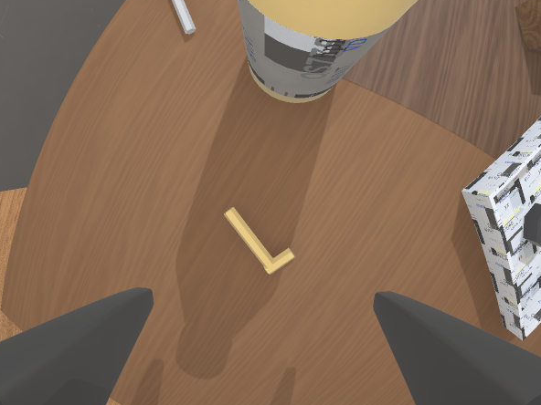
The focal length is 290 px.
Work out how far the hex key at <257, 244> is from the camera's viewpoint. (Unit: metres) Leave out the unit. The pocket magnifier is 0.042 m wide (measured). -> 0.176
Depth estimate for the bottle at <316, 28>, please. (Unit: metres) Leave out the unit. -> 0.067
